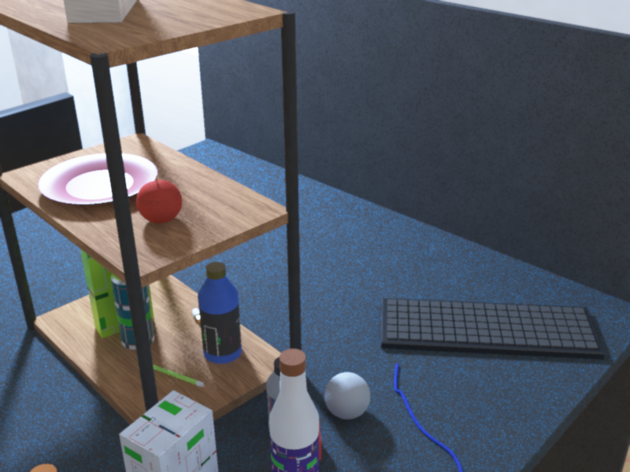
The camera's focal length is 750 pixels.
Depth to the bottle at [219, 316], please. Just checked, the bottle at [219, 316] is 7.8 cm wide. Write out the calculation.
Real span = 7.8 cm (as stated)
Endpoints: (199, 314), (239, 311)
Apparent span = √((239 − 199)² + (314 − 311)²) = 40 px
Distance = focal length × real span ÷ apparent span = 750 × 7.8 ÷ 40 = 146.2 cm
